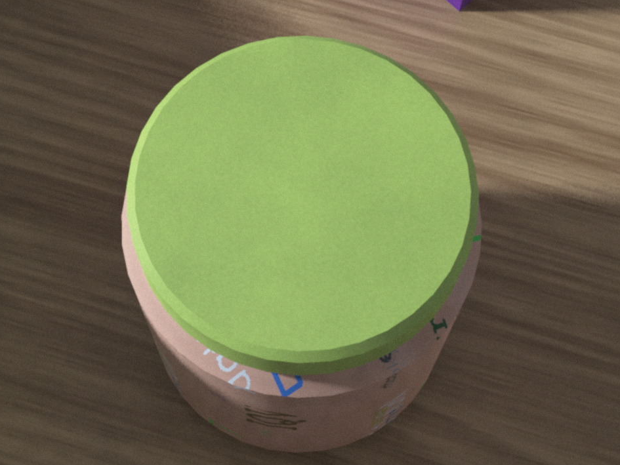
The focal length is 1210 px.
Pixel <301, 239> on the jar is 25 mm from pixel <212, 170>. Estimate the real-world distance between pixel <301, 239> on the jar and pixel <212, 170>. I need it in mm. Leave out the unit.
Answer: 25
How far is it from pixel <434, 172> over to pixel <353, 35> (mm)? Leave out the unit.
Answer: 131
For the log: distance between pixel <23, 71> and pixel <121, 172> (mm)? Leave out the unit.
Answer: 47
